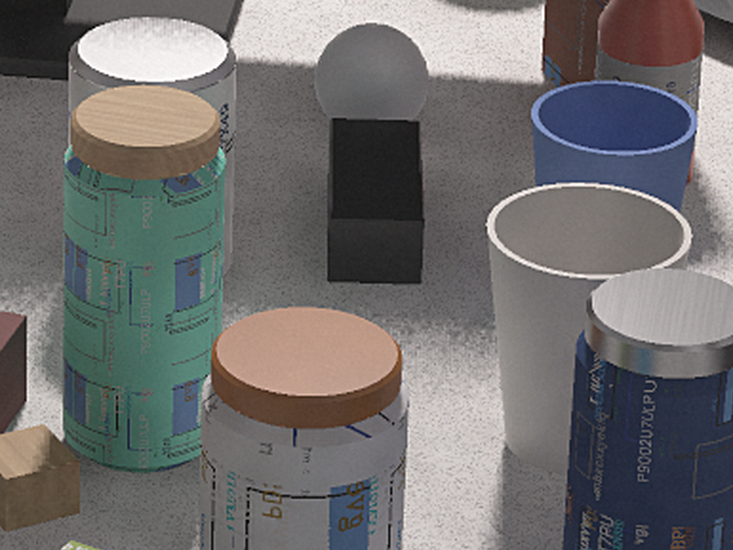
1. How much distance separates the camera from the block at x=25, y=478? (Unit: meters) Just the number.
1.82
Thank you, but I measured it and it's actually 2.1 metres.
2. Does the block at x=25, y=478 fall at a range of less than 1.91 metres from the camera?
no
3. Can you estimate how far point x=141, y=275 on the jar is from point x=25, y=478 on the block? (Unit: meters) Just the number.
0.11
